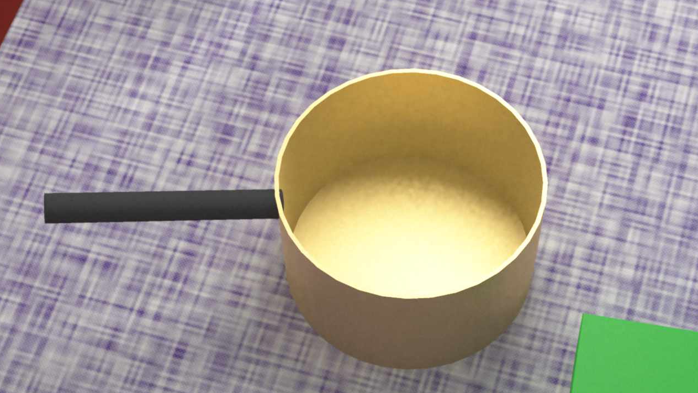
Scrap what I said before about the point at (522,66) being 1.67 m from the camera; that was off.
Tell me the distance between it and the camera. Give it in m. roughly 1.58 m
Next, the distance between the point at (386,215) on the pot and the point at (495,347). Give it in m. roughly 0.14 m
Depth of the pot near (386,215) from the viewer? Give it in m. roughly 1.5 m
